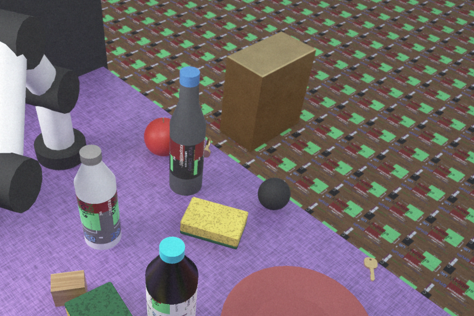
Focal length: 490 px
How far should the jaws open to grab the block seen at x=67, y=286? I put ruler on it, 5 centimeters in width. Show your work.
Real size = 5.0 cm (as stated)
Answer: 5.0 cm
